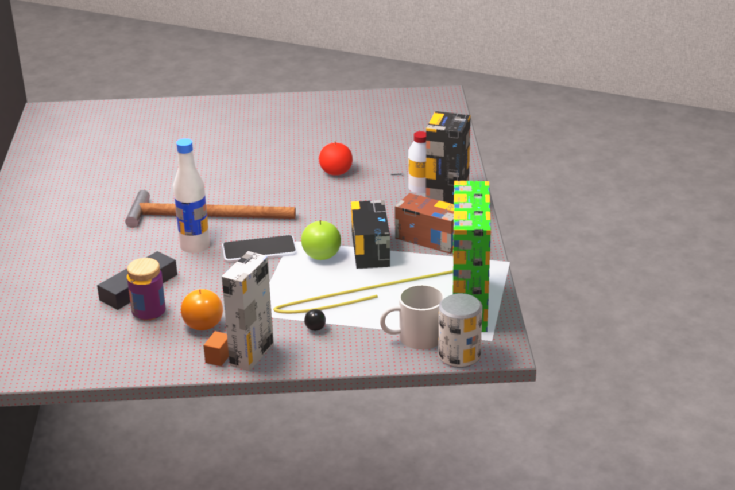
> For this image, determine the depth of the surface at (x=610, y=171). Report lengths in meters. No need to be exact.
4.2 metres.
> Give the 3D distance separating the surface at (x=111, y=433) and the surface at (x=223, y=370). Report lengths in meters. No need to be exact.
0.9 metres.
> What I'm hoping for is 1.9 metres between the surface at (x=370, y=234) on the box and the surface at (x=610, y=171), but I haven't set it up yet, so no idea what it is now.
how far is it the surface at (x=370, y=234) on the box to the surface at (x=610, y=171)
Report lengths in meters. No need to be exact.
1.8 metres.
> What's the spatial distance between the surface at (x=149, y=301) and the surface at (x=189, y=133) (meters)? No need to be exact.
0.8 metres.
